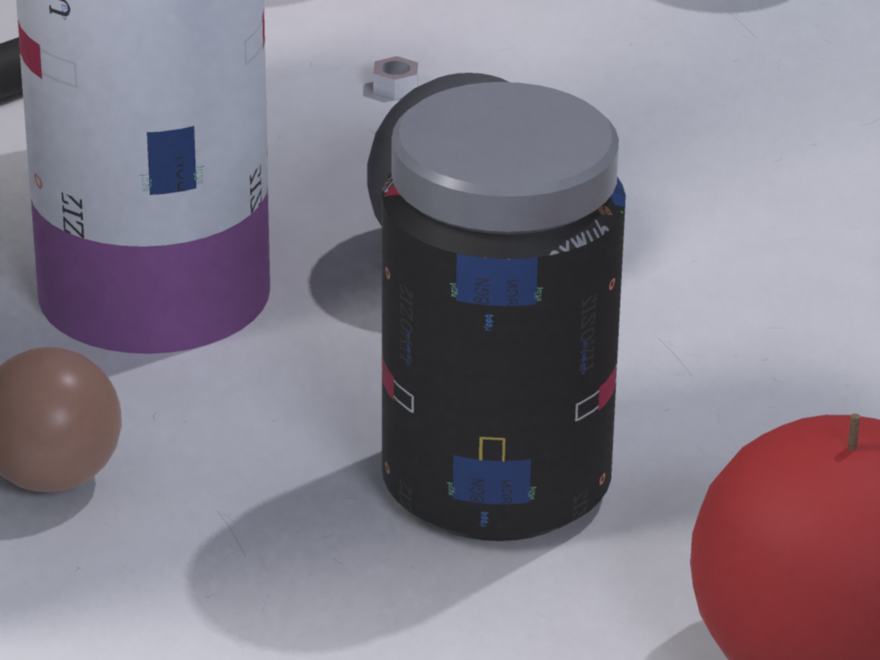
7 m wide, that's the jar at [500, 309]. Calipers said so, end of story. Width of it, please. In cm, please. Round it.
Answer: Roughly 7cm. The 7 m figure must have the wrong number or unit.
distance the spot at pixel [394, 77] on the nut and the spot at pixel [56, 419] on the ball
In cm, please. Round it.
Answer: ~27cm
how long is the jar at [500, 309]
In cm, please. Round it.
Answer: ~13cm
